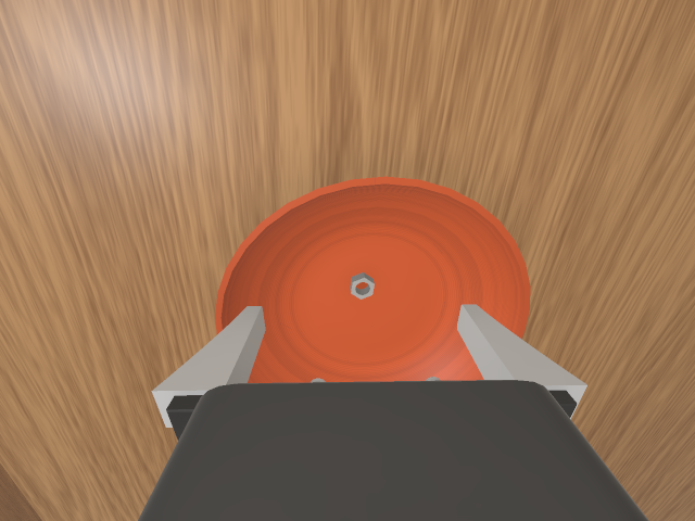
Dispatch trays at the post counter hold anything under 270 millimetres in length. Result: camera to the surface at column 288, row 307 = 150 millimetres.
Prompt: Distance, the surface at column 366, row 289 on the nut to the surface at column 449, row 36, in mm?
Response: 109 millimetres.

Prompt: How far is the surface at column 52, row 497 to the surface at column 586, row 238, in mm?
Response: 392 millimetres.

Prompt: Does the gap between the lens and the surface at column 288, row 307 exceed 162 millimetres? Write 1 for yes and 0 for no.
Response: 0

